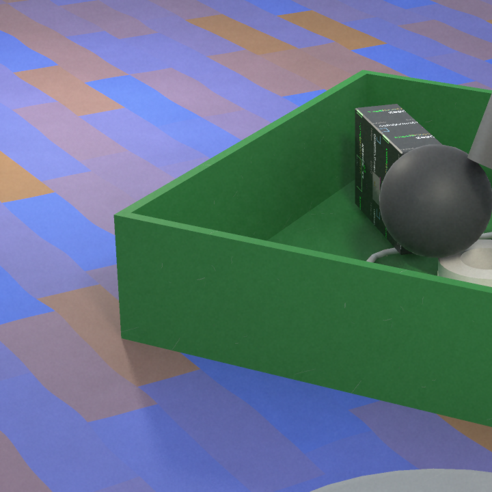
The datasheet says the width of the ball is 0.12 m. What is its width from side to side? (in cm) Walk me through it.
Physical size ≈ 12.0 cm (your figure)
So the width is 12.0 cm.
